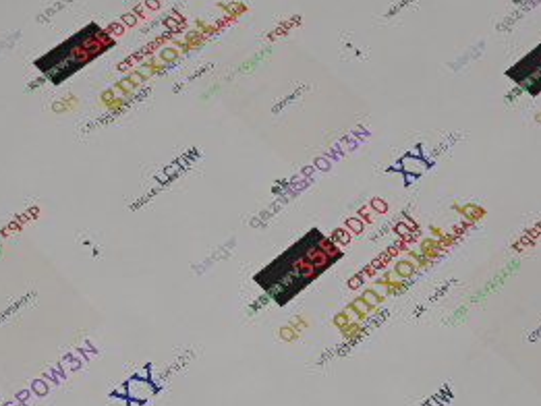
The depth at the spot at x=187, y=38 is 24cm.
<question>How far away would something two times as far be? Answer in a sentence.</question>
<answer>That comes to 48cm.</answer>
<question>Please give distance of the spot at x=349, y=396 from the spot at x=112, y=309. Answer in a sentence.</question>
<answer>I get 3.8cm.</answer>
